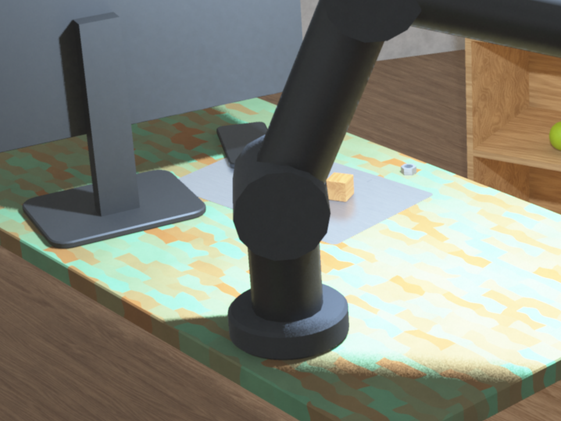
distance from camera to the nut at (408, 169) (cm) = 239
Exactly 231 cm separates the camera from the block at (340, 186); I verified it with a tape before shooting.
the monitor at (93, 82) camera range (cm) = 223
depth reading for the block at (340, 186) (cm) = 231
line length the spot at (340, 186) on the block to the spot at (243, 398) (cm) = 137
